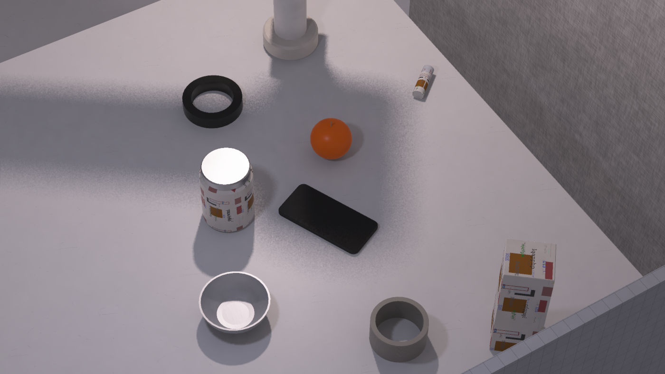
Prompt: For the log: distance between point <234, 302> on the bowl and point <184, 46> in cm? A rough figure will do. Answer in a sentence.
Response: The distance from point <234, 302> on the bowl to point <184, 46> is 59 cm.

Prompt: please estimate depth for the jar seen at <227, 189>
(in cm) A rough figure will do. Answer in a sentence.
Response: The depth of the jar seen at <227, 189> is 225 cm.

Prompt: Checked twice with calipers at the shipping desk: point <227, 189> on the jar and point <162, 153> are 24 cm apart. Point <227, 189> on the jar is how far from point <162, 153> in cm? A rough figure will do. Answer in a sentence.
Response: The distance from point <227, 189> on the jar to point <162, 153> is 24 cm.

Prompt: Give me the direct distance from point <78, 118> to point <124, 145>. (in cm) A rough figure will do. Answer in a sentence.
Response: Measured in 3D, the distance from point <78, 118> to point <124, 145> is 11 cm.

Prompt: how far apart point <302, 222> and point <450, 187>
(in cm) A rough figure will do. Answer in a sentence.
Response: The 3D distance between point <302, 222> and point <450, 187> comes to 27 cm.

